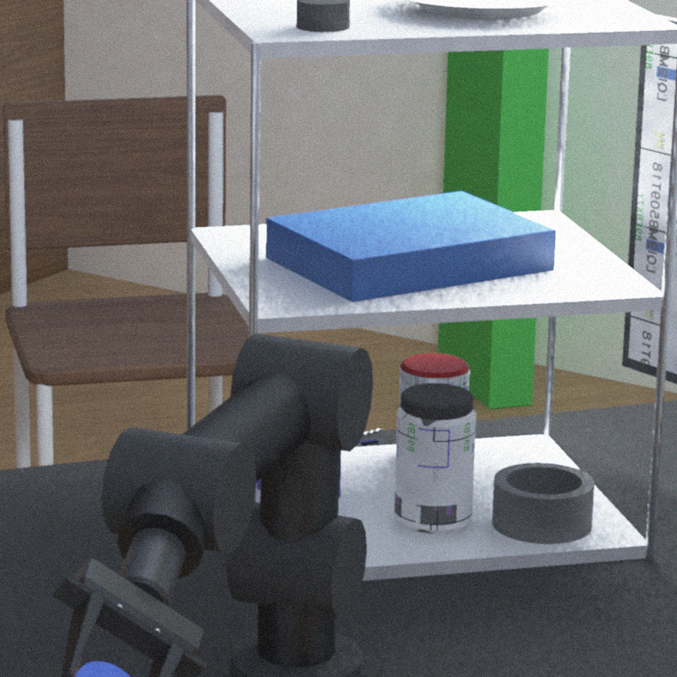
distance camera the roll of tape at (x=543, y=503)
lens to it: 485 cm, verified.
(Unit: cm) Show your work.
Distance = 485.0 cm (your figure)
No estimate is needed, so the answer is 485.0 cm.
